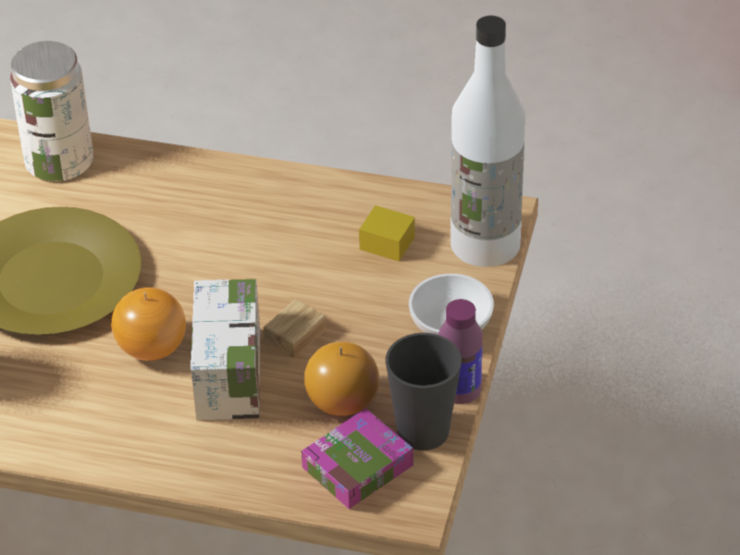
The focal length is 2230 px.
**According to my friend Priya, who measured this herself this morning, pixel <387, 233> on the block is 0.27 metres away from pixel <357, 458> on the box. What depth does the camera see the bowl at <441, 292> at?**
~2.01 metres

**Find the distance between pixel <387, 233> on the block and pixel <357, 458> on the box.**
0.27 metres

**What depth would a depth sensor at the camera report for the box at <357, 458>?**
~1.86 metres

